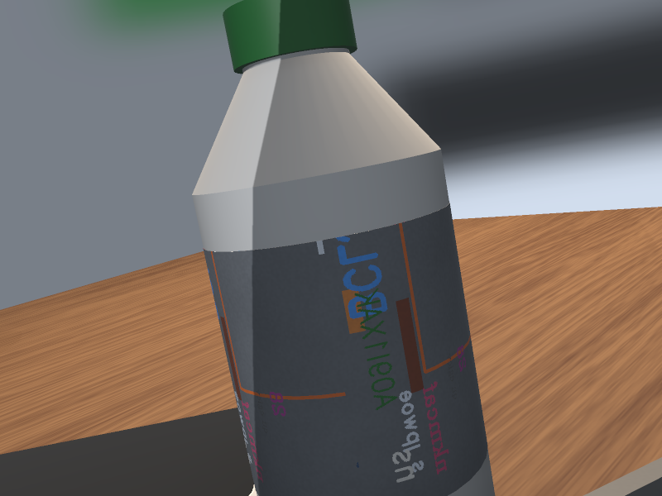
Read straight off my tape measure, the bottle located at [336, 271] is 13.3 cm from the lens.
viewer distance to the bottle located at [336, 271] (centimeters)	13.3
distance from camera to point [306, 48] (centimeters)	14.2
